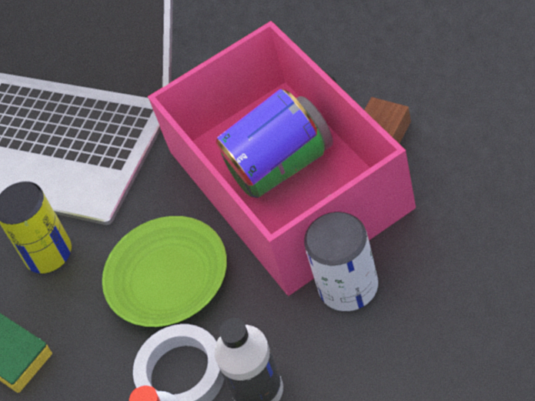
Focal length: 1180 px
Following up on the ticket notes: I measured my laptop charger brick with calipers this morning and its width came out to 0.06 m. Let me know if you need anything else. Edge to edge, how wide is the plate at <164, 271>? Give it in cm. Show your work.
Depth ~ 149.3 cm
Opposite edges: (110, 307), (217, 235)
Span in pixels = sqrt((217 - 110)**2 + (307 - 235)**2) = 129 px
Real span = depth * span in pixels / focal length = 149.3 * 129 / 1180 = 16.3 cm
